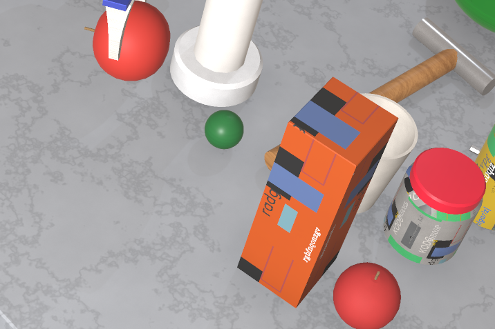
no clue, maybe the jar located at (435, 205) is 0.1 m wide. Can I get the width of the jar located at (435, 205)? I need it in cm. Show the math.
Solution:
Depth: about 117.3 cm
Edges: (398, 187), (470, 224)
Size in pixels = sqrt((470 - 398)^2 + (224 - 187)^2) = 81 px
Focal length: about 1240 px
Real size = depth * size in pixels / focal length = 117.3 * 81 / 1240 = 7.7 cm
